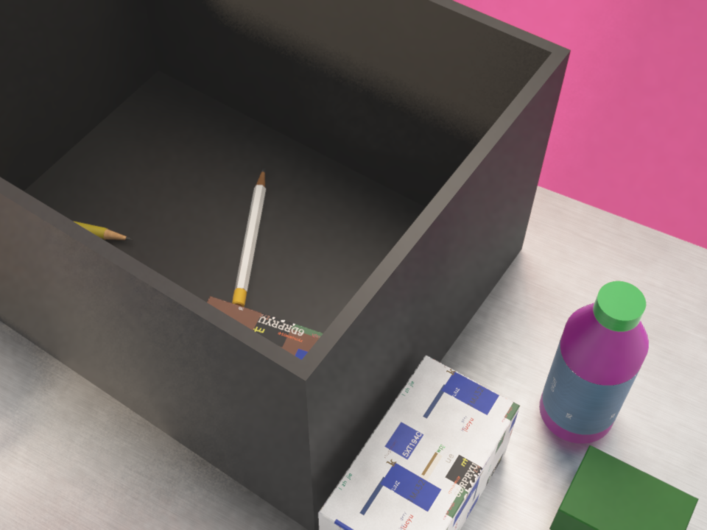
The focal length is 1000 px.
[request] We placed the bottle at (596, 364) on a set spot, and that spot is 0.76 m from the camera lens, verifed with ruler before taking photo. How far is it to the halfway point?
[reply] It works out to 0.38 m.
